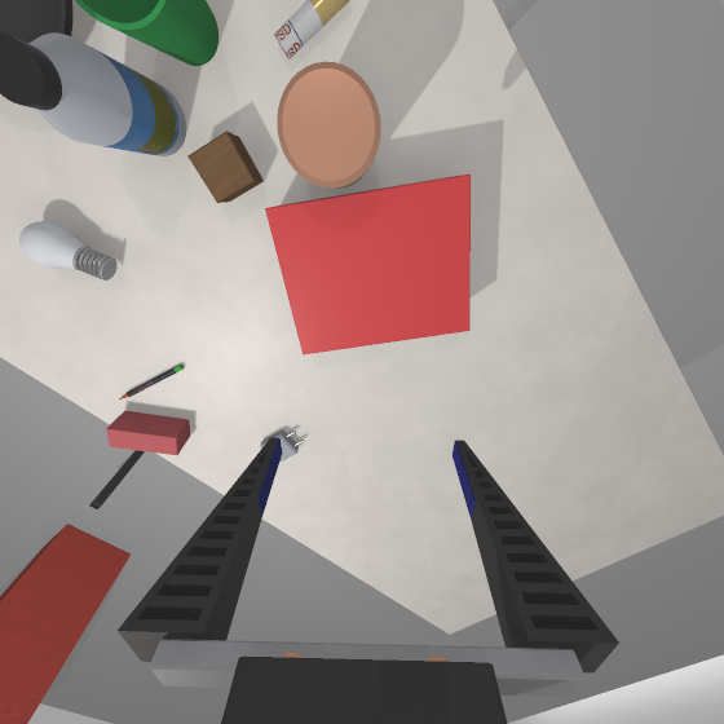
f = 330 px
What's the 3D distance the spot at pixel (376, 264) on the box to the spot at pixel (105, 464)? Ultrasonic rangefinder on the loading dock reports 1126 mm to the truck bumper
Roughly 1860 mm.
